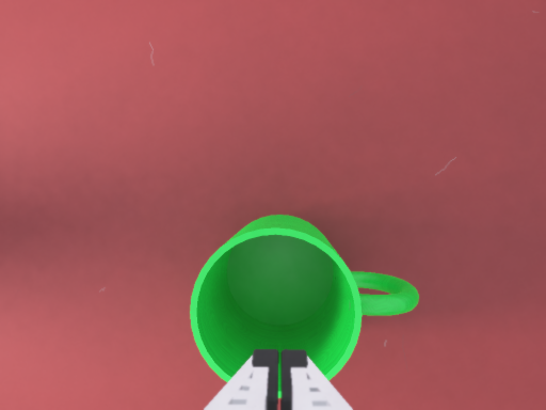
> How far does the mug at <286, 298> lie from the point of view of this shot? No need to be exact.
28 cm
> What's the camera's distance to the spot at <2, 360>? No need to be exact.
29 cm
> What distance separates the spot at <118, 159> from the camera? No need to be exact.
29 cm
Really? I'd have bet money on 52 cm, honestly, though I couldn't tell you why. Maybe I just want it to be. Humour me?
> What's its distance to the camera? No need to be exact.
29 cm
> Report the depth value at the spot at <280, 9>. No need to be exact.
28 cm
